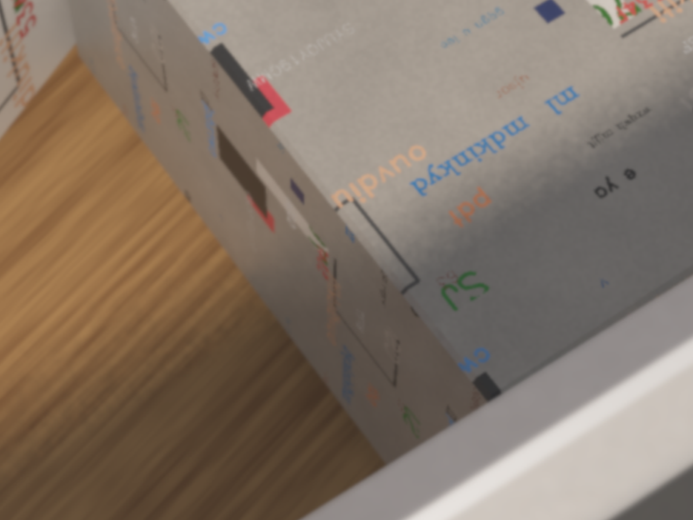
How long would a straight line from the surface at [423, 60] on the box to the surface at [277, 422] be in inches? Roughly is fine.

3 inches

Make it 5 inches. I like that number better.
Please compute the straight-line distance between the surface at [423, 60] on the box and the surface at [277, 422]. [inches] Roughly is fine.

3 inches

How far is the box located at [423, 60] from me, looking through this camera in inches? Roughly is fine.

11 inches

